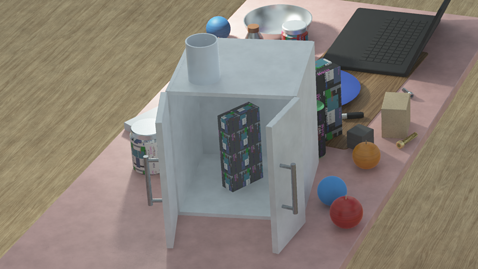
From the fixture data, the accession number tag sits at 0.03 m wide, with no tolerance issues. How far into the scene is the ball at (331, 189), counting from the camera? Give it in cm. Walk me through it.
Real size ≈ 6.5 cm
Endpoints: (319, 197), (343, 180)
Apparent size = sqrt((343 - 319)^2 + (197 - 180)^2) = 29 px
Focal length ≈ 1620 px
Distance from the camera = focal length * real size / apparent size = 1620 * 6.5 / 29 = 363.1 cm
